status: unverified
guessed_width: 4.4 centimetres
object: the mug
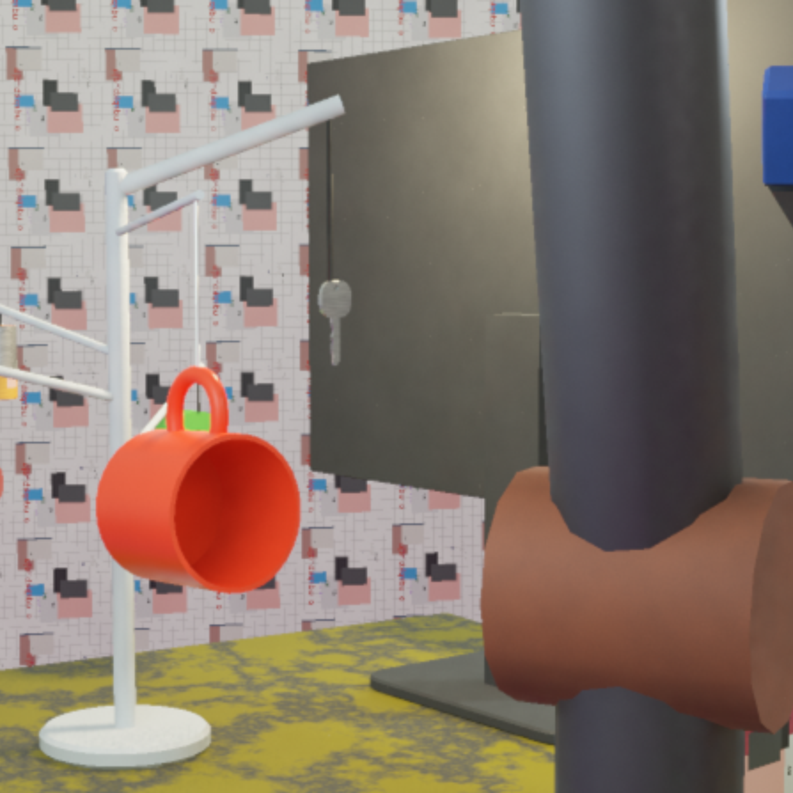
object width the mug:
11 centimetres
